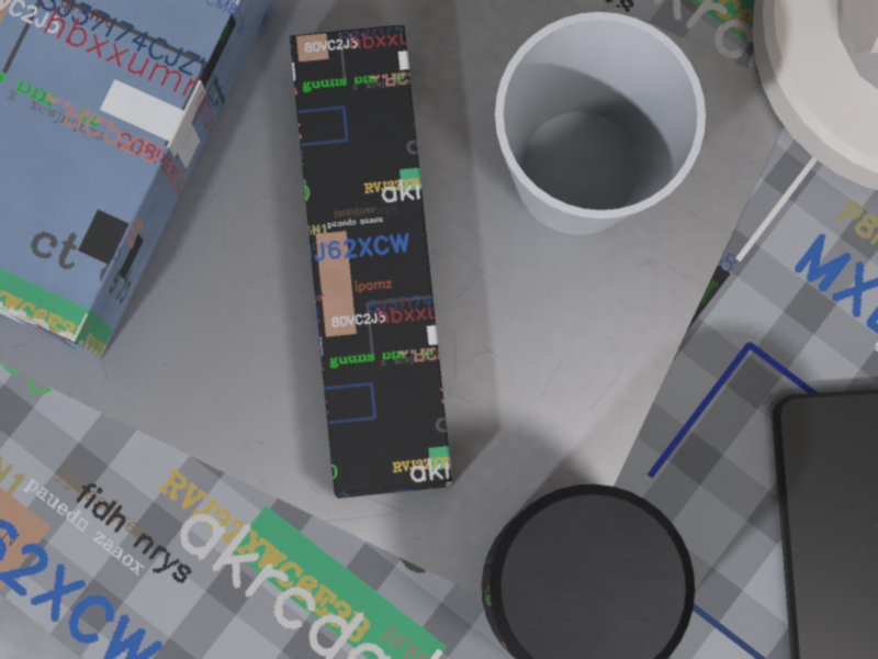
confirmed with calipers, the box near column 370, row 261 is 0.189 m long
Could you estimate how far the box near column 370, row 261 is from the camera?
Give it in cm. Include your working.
True size ≈ 18.9 cm (from the question)
Opposite edges: (347, 29), (393, 492)
Size in the image = sqrt((393 - 347)^2 + (492 - 29)^2) = 465 px
Focal length ≈ 2110 px
Depth = focal length * true size / size in the image = 2110 * 18.9 / 465 = 85.8 cm
